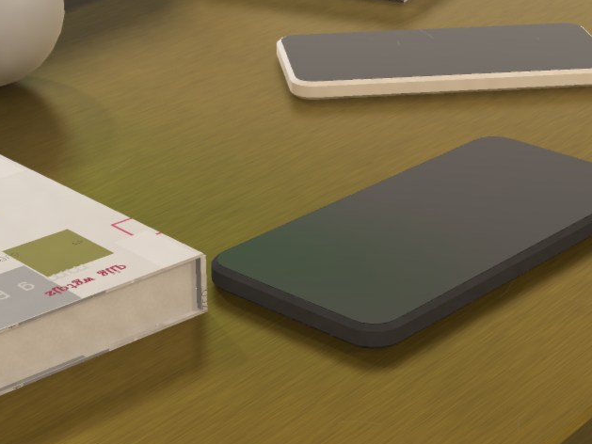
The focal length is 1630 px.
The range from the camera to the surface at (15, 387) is 46.9 centimetres.
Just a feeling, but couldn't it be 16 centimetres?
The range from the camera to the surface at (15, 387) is 46.9 centimetres.
